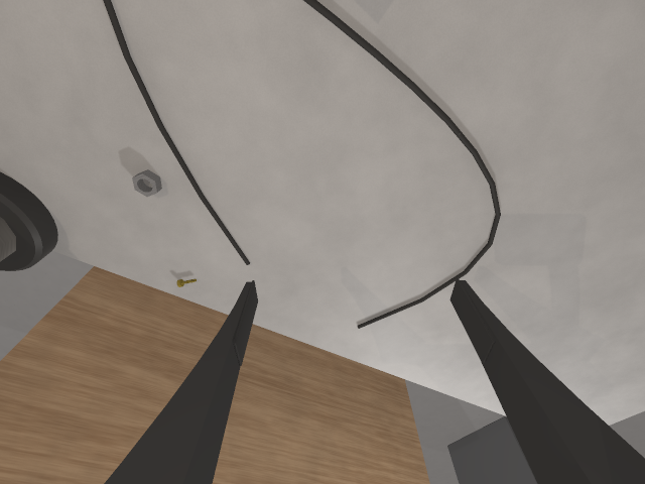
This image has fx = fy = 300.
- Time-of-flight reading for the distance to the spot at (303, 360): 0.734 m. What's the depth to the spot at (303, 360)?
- 0.734 m
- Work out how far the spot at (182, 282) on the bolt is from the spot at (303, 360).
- 0.532 m
